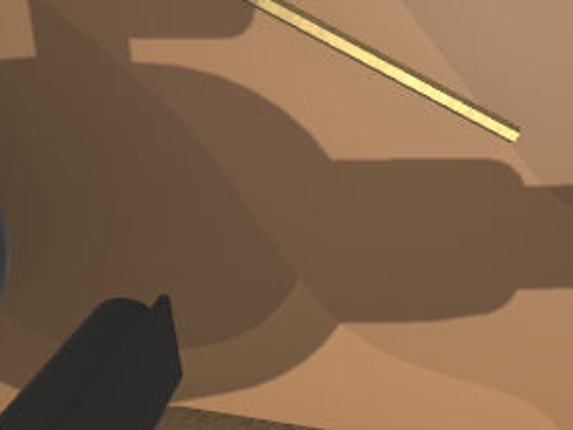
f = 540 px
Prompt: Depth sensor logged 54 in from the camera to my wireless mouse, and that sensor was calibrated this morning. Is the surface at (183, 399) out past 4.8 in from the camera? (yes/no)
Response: Yes.

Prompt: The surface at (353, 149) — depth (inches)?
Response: 4.5 in.

